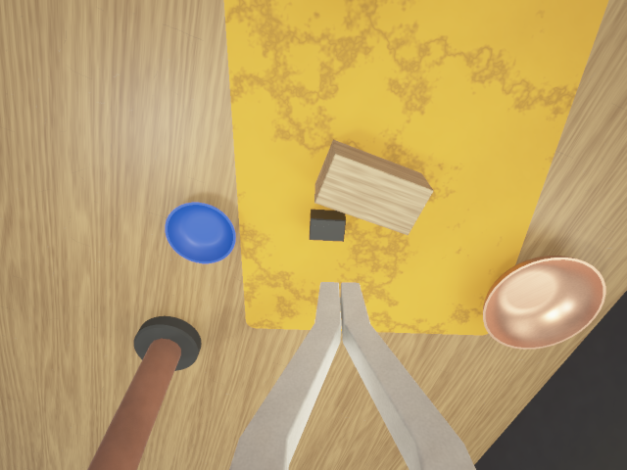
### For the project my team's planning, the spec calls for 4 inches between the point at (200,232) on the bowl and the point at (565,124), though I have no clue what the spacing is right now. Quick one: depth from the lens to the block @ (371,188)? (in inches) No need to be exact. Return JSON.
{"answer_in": 15}

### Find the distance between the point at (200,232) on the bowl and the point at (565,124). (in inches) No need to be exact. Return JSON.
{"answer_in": 17}

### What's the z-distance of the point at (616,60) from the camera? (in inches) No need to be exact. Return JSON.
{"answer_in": 14}

